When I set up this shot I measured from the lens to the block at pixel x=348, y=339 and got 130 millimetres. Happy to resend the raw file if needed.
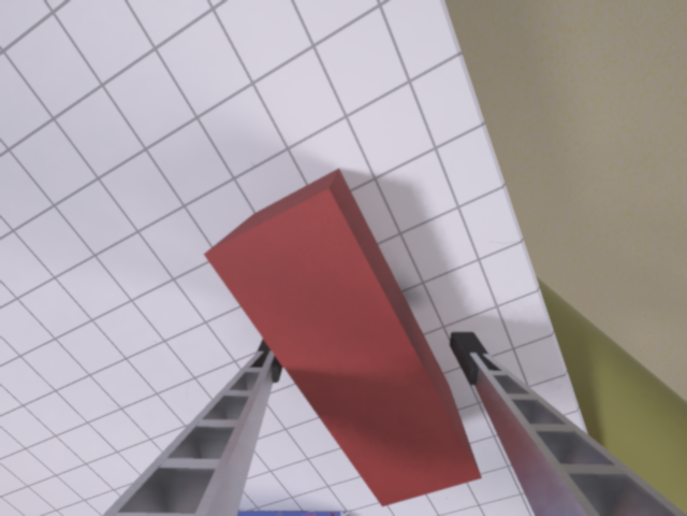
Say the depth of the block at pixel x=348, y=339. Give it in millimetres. 130
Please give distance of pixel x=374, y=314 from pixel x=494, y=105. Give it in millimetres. 1322
